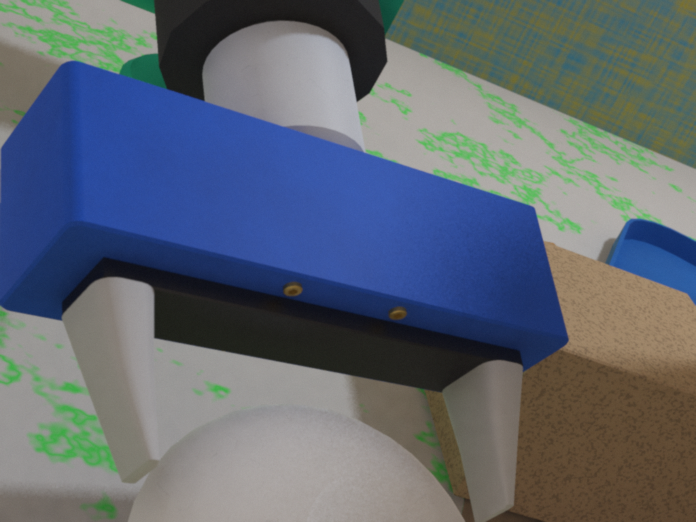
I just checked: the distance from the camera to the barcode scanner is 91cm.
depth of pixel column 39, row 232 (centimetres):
28.3
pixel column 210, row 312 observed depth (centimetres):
30.1
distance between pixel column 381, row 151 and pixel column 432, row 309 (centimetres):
47.8
